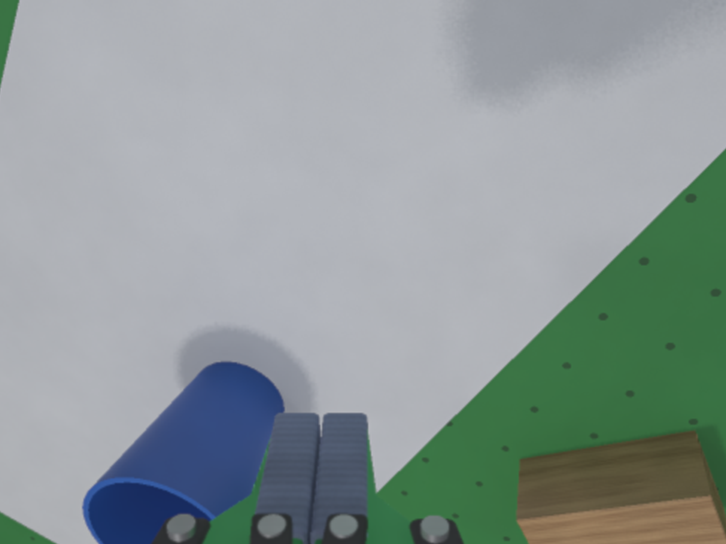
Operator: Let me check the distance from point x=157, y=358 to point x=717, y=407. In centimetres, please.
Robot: approx. 28.9 centimetres
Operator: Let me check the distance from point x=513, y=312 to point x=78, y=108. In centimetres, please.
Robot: approx. 22.1 centimetres
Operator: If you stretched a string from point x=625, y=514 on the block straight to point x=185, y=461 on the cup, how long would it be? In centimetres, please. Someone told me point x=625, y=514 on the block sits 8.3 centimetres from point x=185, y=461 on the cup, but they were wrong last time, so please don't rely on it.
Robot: approx. 19.8 centimetres
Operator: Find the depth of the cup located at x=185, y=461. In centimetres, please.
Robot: approx. 29.8 centimetres
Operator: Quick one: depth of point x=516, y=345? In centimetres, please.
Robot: approx. 31.7 centimetres
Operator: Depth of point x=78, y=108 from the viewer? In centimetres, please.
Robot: approx. 30.6 centimetres
